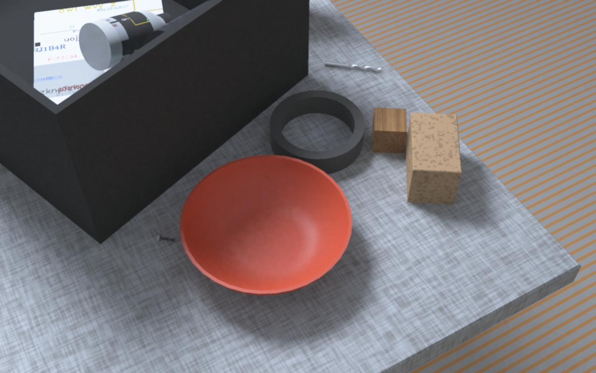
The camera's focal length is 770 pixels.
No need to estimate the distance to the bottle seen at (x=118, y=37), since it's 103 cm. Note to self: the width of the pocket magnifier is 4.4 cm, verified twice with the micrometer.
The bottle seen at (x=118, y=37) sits 103 cm from the camera.
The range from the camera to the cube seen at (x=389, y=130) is 102 cm.
